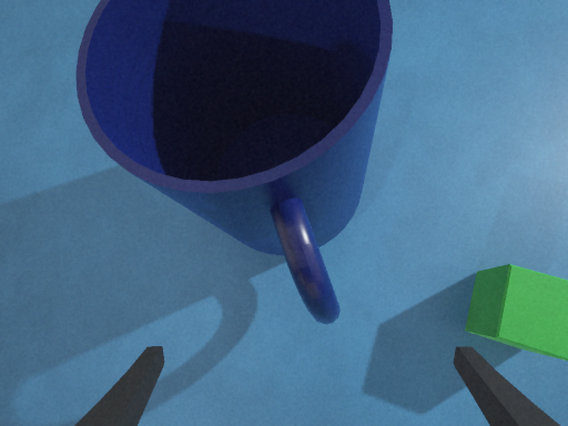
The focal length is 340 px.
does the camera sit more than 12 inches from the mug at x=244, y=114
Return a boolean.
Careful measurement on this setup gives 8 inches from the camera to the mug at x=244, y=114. False
